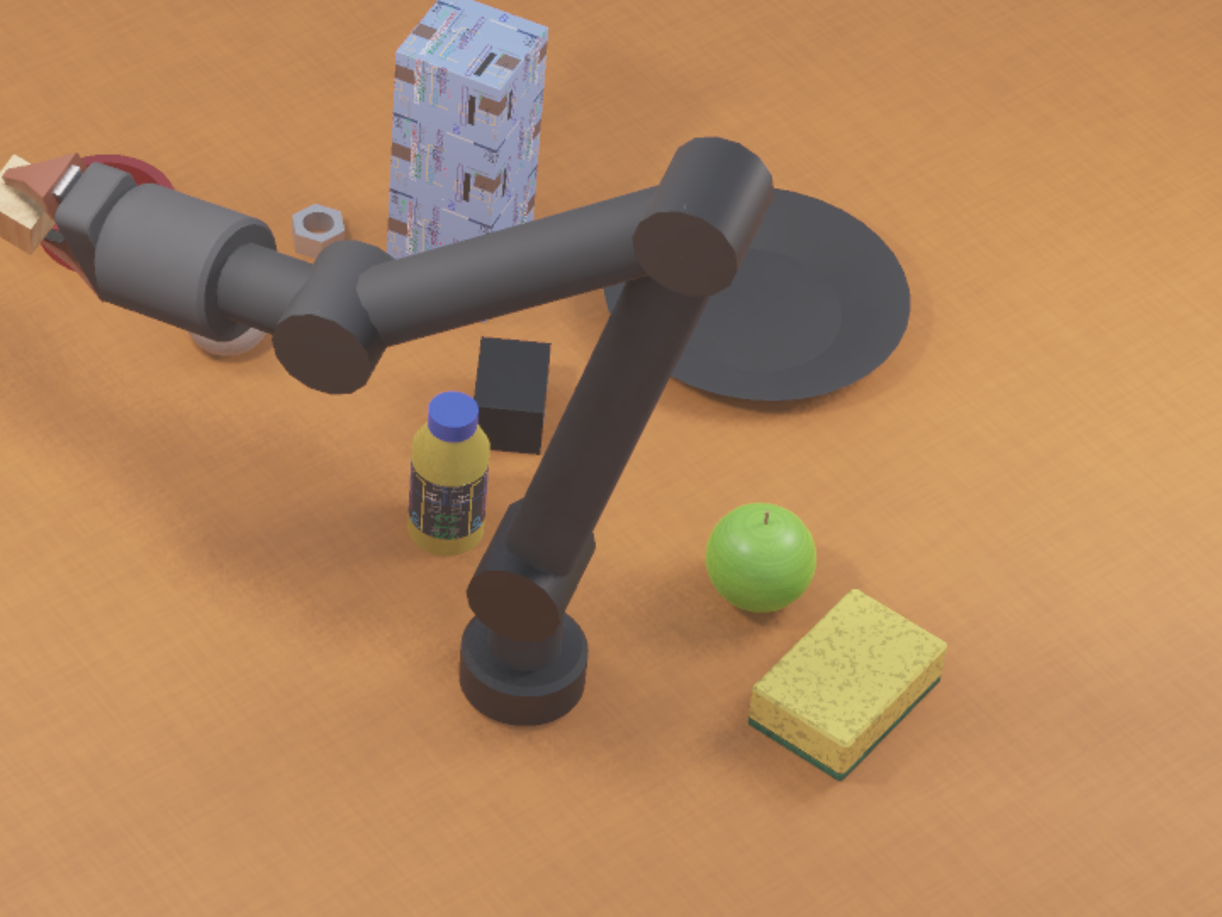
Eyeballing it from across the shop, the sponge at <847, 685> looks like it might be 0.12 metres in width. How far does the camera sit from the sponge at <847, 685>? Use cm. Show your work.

Actual size ≈ 7.5 cm
Endpoints: (801, 639), (892, 728)
Apparent size = sqrt((892 - 801)^2 + (728 - 639)^2) = 127 px
Focal length ≈ 4170 px
Distance = focal length * actual size / apparent size = 4170 * 7.5 / 127 = 246.3 cm
